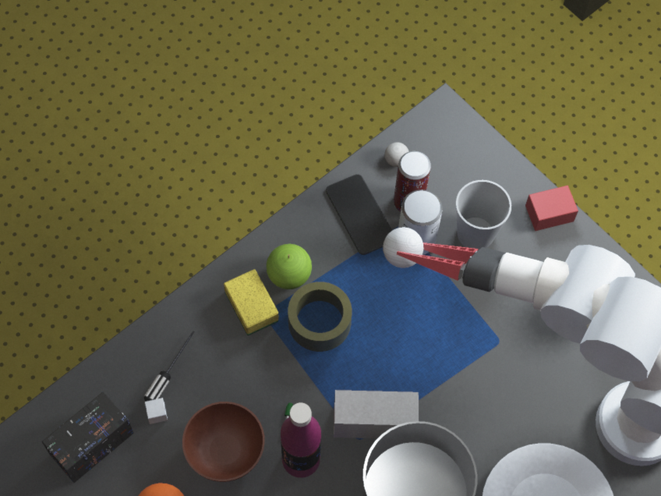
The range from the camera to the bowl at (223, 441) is 7 ft.
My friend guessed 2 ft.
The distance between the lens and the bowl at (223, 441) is 7 ft.
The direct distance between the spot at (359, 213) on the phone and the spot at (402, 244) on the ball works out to 1 ft.
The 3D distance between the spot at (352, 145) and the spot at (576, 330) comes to 5 ft.
